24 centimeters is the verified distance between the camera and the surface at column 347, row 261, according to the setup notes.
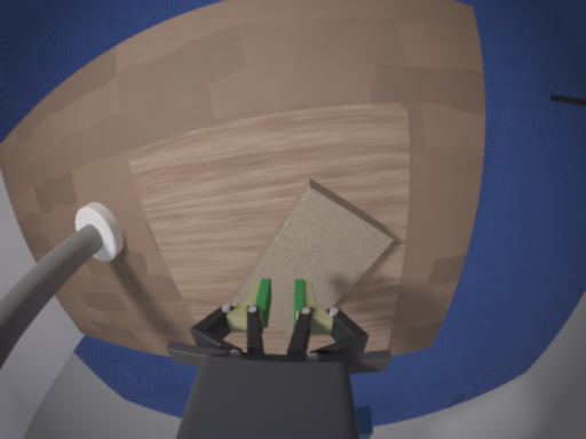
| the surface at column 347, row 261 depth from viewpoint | 24 centimeters |
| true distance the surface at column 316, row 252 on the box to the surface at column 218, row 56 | 22 centimeters |
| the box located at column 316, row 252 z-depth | 24 centimeters |
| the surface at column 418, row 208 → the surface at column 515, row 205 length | 162 centimeters |
